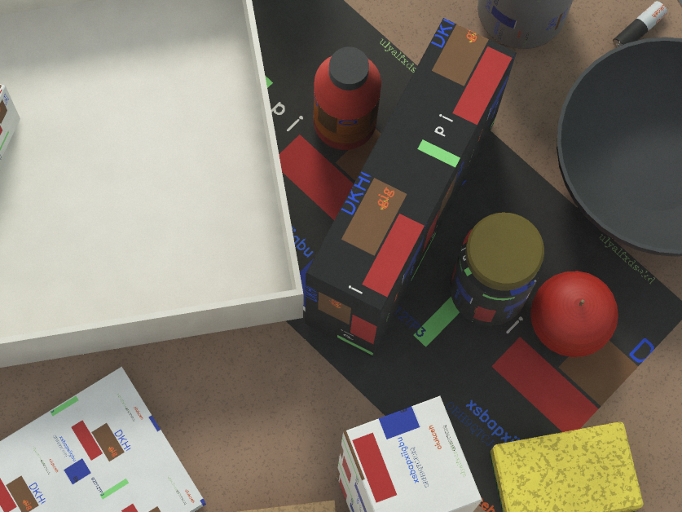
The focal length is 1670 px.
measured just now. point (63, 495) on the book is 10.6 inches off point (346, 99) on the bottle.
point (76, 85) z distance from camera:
39.1 inches.
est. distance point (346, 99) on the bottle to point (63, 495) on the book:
10.6 inches.
